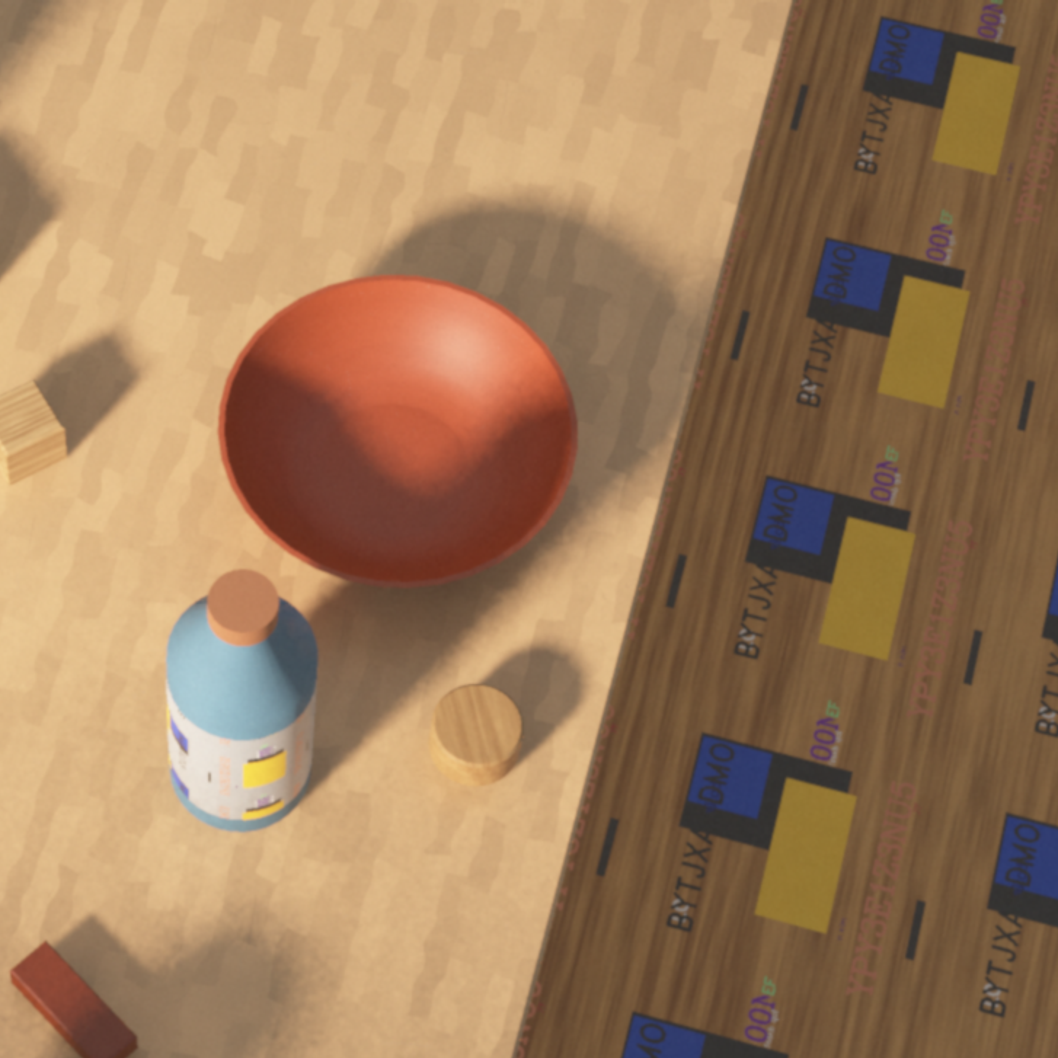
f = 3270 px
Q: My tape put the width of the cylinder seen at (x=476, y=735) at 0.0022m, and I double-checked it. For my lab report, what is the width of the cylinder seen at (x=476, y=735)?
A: 0.0022m can't be right. It looks like about 0.04m.
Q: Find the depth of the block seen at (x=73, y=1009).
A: 1.45m.
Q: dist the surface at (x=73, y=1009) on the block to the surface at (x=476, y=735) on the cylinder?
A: 0.23m.
